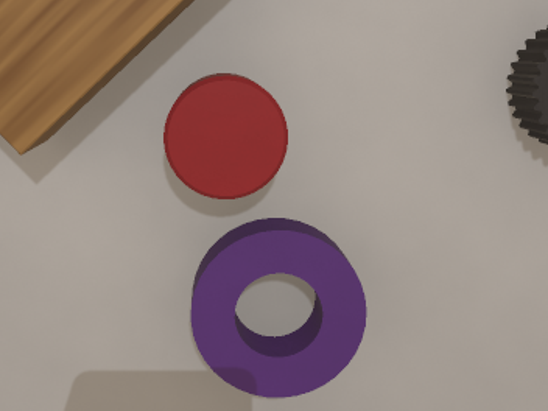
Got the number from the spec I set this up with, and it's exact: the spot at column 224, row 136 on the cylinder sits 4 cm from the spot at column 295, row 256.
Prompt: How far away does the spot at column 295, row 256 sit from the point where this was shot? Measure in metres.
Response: 0.197

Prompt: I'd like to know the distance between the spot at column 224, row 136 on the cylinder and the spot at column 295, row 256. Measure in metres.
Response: 0.04

